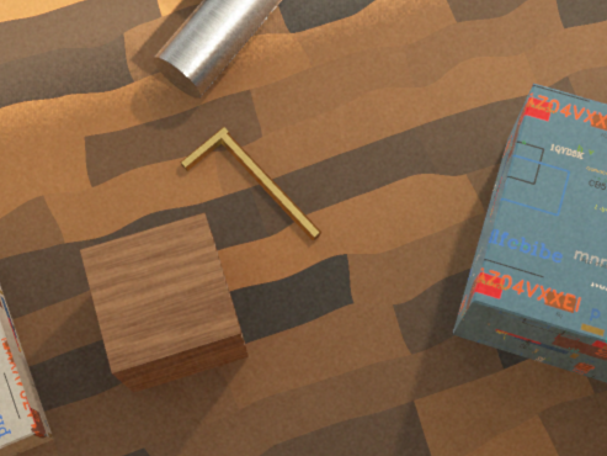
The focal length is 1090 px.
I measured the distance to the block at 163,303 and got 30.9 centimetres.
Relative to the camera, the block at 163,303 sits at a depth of 30.9 centimetres.
